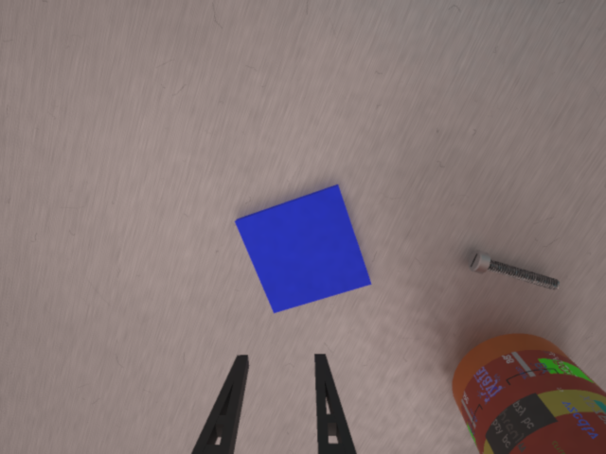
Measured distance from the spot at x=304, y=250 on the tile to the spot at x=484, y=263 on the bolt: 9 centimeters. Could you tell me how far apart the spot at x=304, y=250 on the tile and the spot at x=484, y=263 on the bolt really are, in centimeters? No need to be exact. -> 9 centimeters
